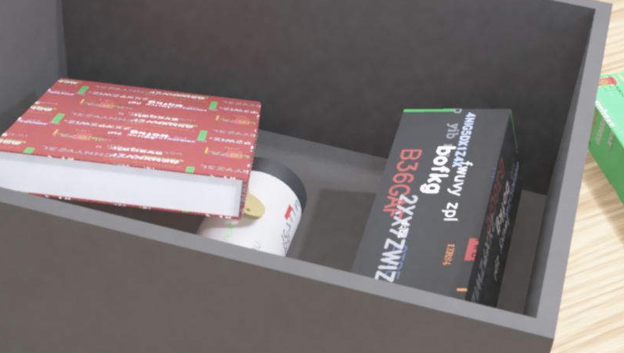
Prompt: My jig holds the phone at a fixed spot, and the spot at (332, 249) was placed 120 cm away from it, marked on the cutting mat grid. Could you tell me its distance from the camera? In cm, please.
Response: Depth: 120 cm.

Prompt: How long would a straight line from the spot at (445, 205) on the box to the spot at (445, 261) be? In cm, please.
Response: I get 6.5 cm.

